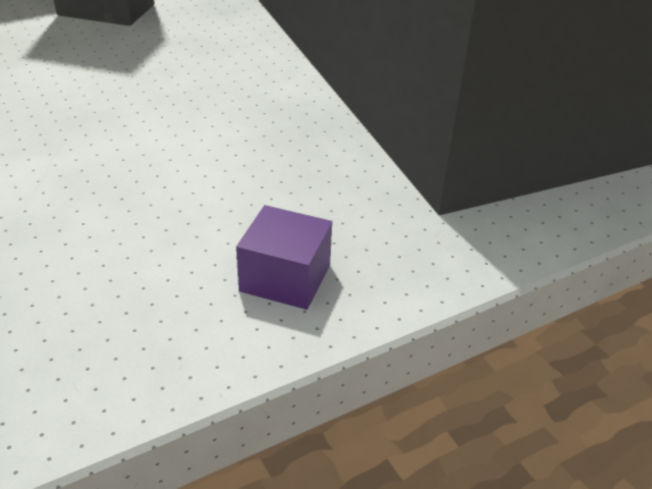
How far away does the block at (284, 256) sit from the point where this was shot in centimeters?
Around 25.7 centimeters.

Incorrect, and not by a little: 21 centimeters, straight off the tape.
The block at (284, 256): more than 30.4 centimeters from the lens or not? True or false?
false

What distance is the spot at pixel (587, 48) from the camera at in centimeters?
Depth: 23.5 centimeters.

